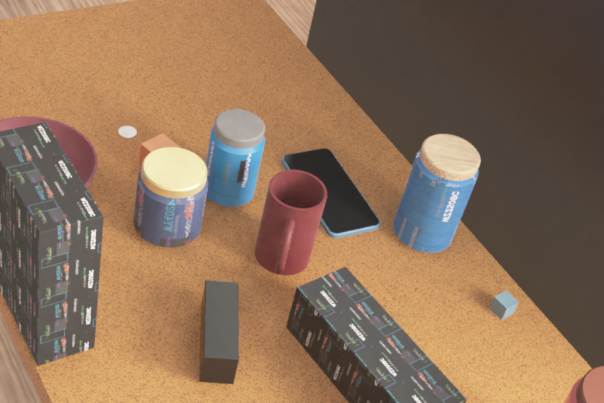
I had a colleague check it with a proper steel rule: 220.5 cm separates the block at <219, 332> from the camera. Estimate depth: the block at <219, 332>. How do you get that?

Distance from the camera ≈ 220.5 cm, as given
So the depth is 220.5 cm.
